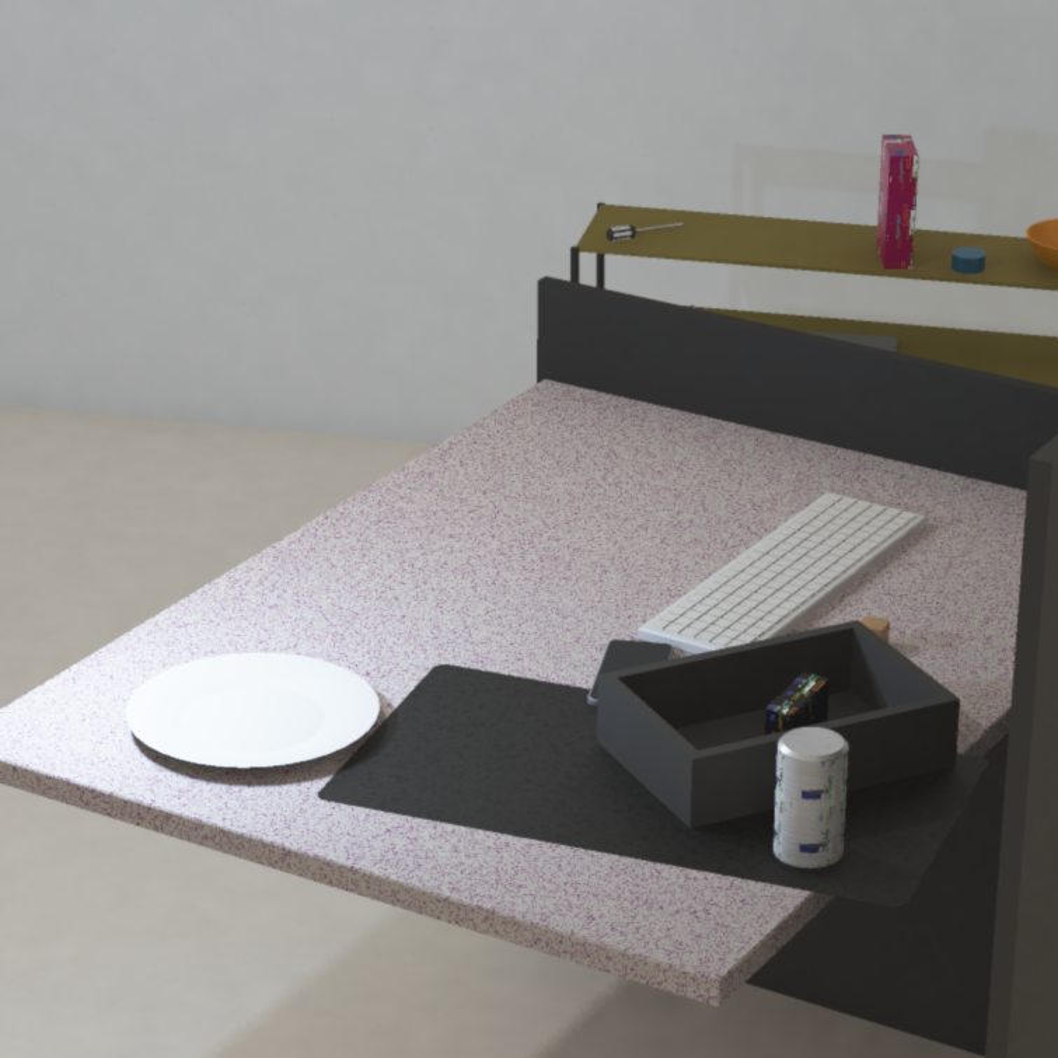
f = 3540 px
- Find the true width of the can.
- 6 cm
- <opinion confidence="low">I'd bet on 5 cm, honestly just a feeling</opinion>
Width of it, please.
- 6 cm
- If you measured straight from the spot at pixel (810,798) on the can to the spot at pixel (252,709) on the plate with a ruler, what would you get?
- 64 cm
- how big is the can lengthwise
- 13 cm
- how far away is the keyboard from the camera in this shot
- 389 cm
